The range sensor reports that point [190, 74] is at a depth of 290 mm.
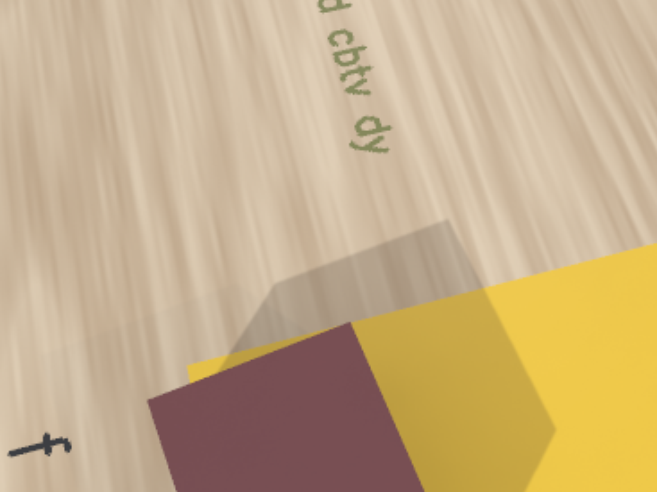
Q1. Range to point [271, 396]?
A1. 219 mm

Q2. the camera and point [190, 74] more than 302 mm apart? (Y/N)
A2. N

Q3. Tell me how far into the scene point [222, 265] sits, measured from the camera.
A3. 260 mm

